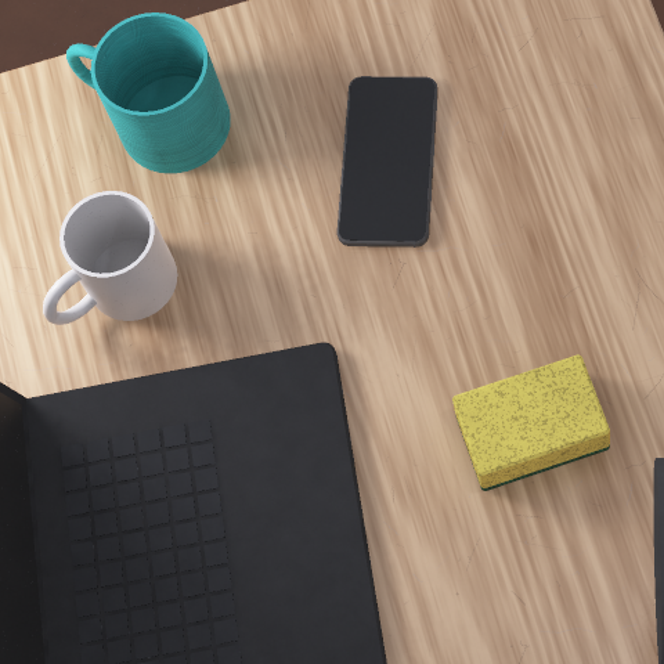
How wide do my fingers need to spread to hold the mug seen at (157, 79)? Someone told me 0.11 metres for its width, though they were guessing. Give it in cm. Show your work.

Distance from the camera ≈ 142.8 cm
Edges: (110, 118), (214, 66)
Size in the image = √((214 − 110)² + (118 − 66)²) = 116 px
Focal length ≈ 1910 px
Real size = distance from the camera × size in the image ÷ focal length = 142.8 × 116 ÷ 1910 = 8.7 cm
